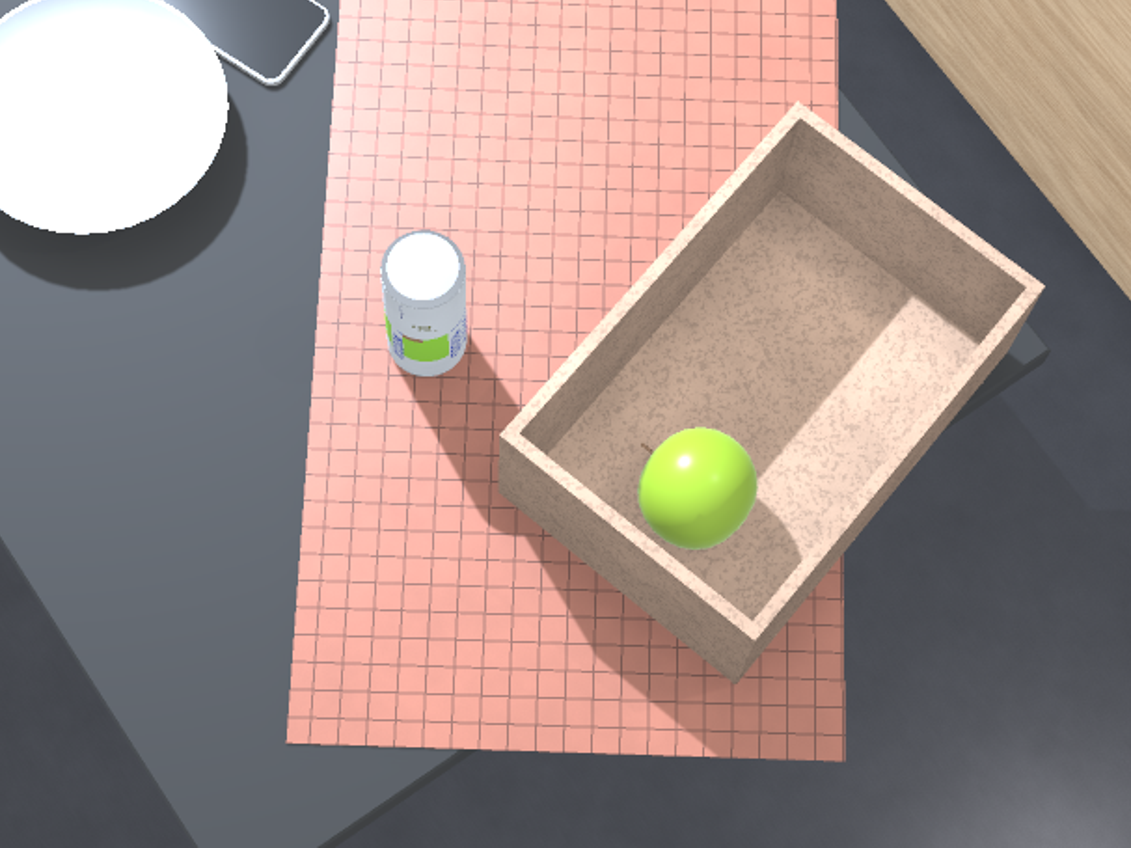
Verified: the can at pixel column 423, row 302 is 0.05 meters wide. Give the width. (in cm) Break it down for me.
Actual size: about 5.0 cm (as stated)
There's nothing to calculate: the width is 5.0 cm.
